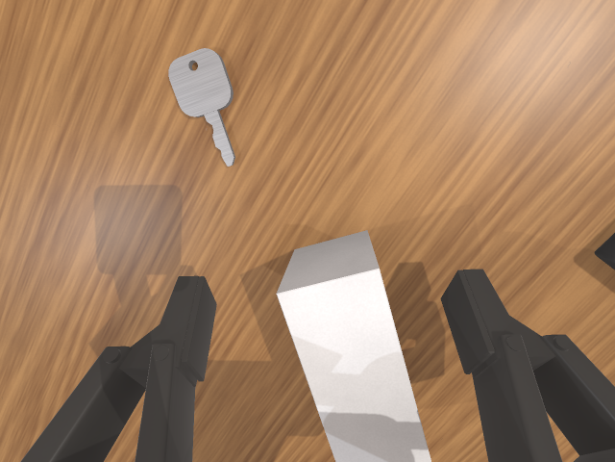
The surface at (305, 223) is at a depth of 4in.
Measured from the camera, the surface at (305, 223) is 4in away.
